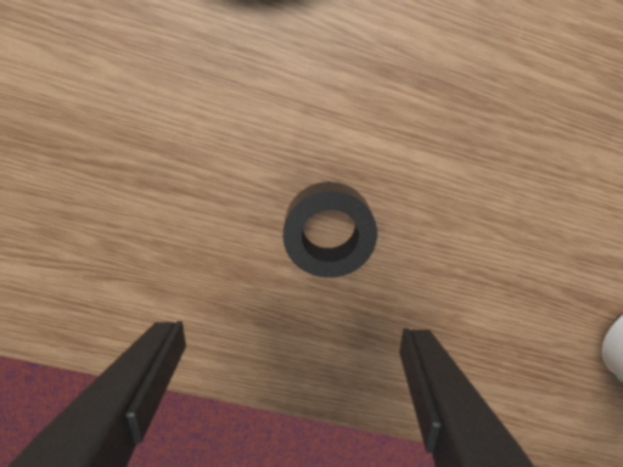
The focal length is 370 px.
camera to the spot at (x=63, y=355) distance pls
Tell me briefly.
The range from the camera to the spot at (x=63, y=355) is 26.3 centimeters.

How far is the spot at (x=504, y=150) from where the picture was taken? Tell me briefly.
The range from the camera to the spot at (x=504, y=150) is 20.5 centimeters.

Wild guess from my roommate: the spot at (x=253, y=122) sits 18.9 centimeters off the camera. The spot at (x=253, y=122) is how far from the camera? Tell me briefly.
Measured from the camera, the spot at (x=253, y=122) is 19.9 centimeters away.

